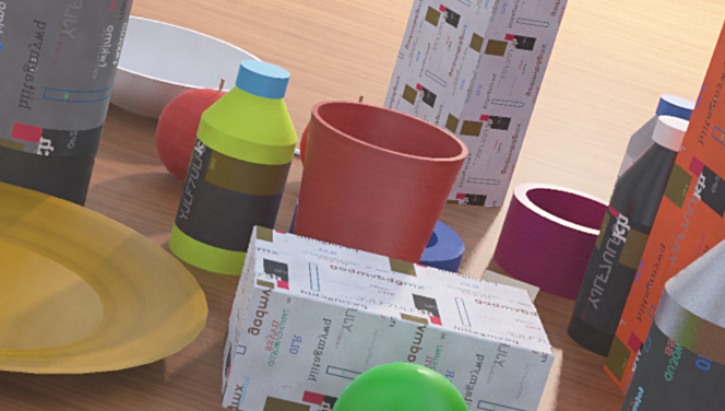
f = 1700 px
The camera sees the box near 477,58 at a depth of 1207 mm.
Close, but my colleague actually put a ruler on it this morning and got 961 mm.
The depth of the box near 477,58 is 961 mm.
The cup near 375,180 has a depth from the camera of 731 mm.
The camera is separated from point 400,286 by 686 mm.
